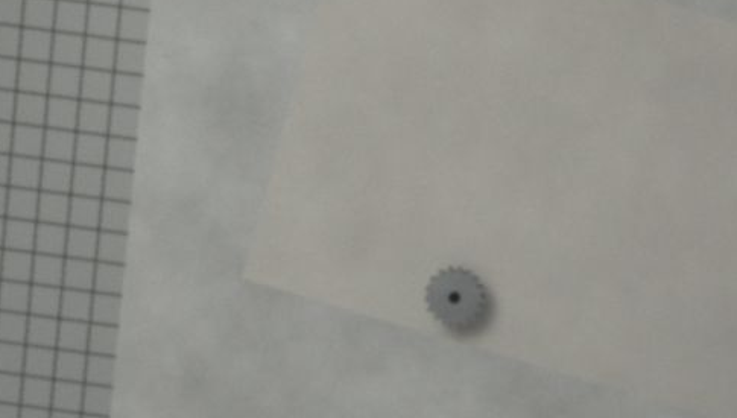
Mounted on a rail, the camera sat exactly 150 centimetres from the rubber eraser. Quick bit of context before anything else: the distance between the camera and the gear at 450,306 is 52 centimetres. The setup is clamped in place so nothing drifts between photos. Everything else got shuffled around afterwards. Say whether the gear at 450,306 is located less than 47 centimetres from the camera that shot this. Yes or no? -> no
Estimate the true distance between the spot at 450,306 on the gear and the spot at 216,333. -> 17 centimetres
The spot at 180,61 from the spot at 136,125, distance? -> It comes to 104 centimetres.
